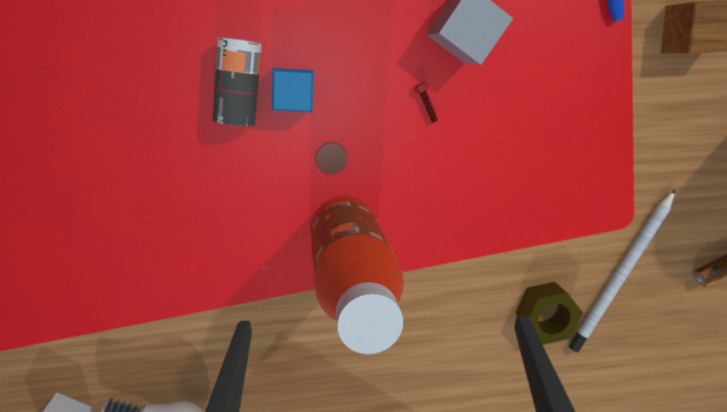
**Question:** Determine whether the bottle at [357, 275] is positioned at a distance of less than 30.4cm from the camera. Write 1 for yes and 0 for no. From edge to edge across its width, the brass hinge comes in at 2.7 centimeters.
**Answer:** 1.

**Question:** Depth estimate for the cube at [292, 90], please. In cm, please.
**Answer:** 32.6cm.

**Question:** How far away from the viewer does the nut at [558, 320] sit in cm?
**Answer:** 41.1cm.

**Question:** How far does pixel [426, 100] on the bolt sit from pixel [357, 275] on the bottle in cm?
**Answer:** 14.7cm.

